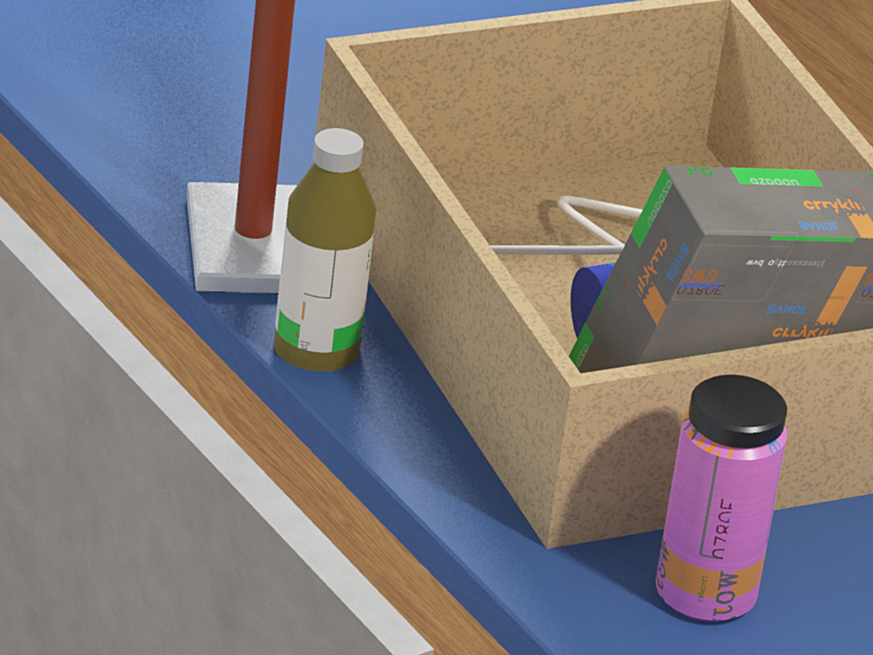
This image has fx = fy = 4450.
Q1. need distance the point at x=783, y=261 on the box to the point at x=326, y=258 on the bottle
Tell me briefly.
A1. Roughly 0.3 m in a straight line.

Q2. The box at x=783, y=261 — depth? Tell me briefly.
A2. Maybe 2.63 m.

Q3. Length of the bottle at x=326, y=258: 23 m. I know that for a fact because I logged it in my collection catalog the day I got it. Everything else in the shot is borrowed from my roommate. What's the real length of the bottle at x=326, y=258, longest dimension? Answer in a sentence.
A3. 23 m can't be right. It looks like about 0.16 m.

